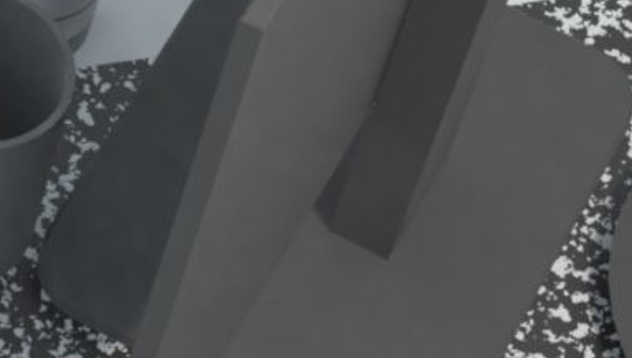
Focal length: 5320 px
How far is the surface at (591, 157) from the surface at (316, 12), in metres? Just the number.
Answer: 0.42
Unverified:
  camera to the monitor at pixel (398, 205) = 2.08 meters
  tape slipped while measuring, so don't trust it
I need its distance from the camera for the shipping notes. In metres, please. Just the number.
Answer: 1.96
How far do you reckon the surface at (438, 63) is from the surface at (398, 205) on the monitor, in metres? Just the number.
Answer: 0.09
